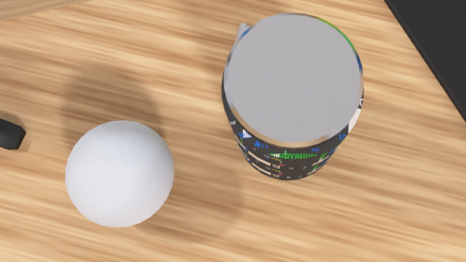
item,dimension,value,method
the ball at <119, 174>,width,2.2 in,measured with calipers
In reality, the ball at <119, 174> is 2.2 in wide.
